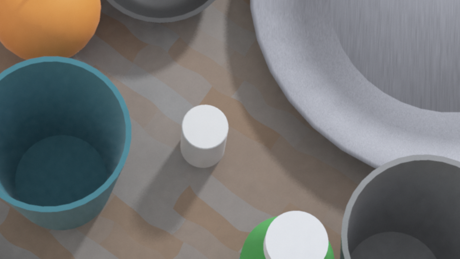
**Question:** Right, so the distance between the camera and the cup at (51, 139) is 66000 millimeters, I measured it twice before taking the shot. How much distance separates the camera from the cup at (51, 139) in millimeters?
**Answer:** That 66000 millimeters doesn't fit this picture. I'd estimate 788 millimeters.

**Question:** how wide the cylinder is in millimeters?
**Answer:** 26 millimeters

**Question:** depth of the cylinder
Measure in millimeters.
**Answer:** 753 millimeters

